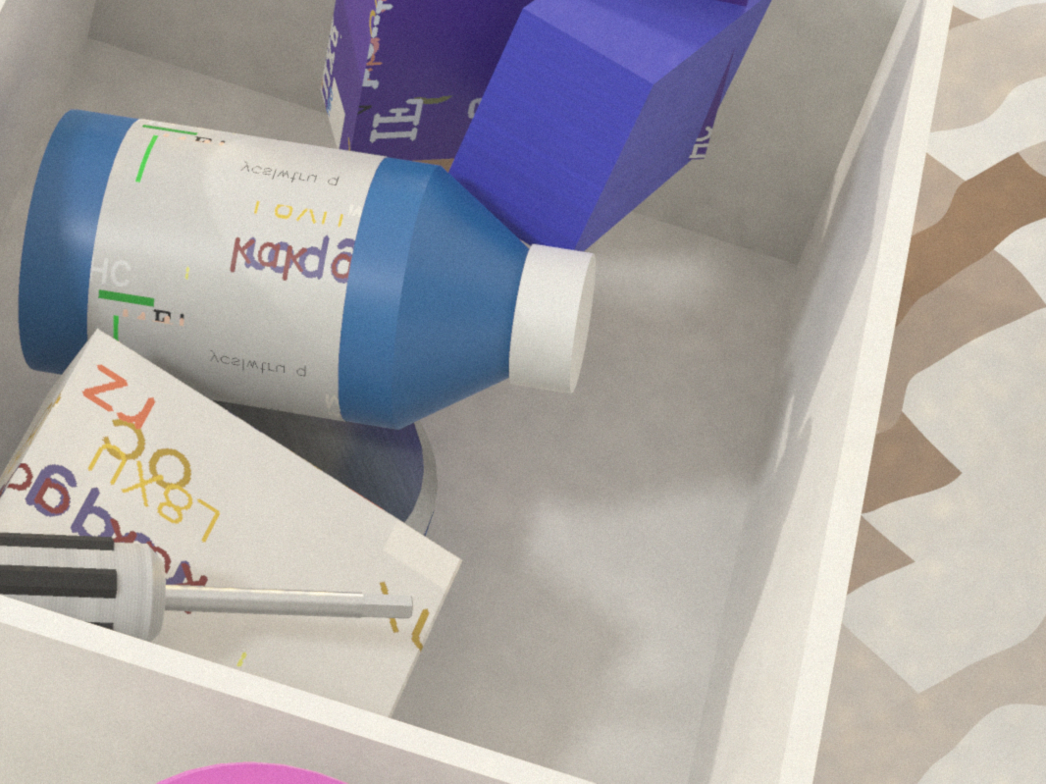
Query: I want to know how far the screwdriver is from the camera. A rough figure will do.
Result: The depth of the screwdriver is 73 cm.
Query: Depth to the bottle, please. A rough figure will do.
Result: The depth of the bottle is 79 cm.
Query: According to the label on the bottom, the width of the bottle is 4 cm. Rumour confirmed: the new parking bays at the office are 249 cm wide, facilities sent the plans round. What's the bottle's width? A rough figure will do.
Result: In reality, the bottle is 4 cm wide.
